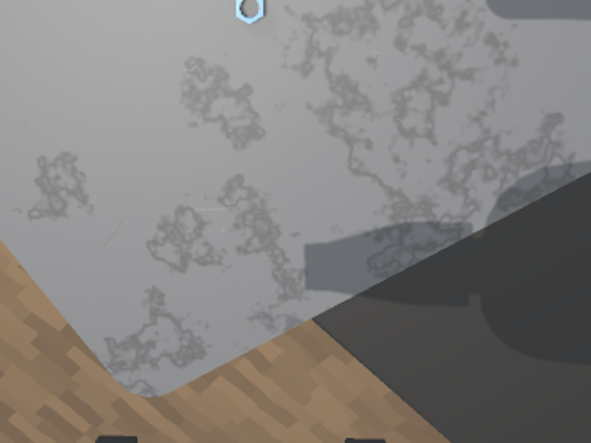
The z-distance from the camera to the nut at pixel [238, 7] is 25 centimetres.
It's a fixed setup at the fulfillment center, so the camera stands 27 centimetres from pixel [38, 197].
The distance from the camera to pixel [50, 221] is 27 centimetres.
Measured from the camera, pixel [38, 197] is 27 centimetres away.
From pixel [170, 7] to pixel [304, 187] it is 8 centimetres.
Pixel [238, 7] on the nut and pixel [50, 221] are 11 centimetres apart.
